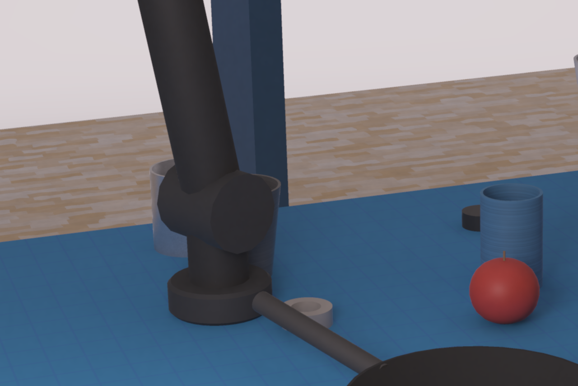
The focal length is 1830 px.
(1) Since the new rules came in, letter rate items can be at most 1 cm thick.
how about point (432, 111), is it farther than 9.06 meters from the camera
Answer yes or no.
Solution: No
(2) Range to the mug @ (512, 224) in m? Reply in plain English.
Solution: Maybe 1.97 meters.
